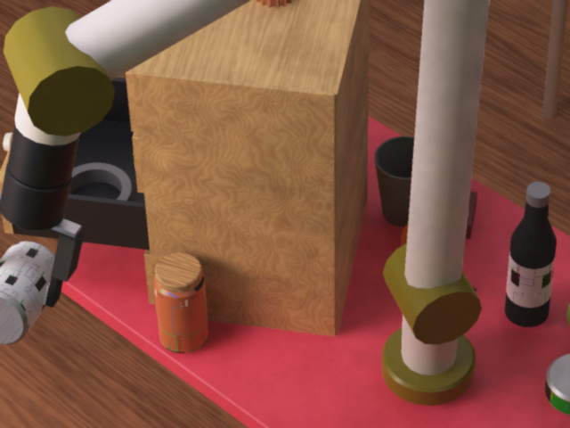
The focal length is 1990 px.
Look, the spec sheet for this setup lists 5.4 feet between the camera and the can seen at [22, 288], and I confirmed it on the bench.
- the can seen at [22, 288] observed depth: 5.4 feet
